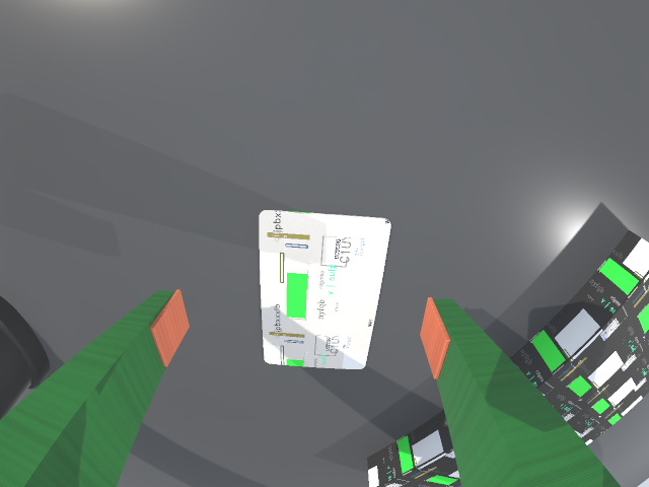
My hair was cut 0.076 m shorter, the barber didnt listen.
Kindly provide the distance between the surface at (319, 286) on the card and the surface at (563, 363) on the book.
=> Just about 0.136 m.
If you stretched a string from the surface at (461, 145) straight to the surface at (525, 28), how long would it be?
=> 0.06 m
